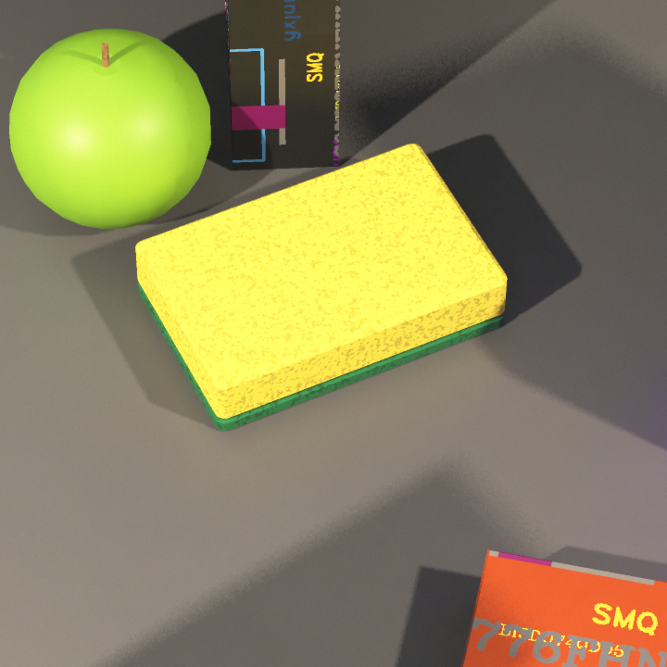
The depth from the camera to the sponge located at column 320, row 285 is 117 cm.
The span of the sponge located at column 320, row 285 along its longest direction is 11.3 cm.
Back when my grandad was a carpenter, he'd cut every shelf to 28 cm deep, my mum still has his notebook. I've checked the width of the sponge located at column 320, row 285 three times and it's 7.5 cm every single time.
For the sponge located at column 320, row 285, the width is 7.5 cm.
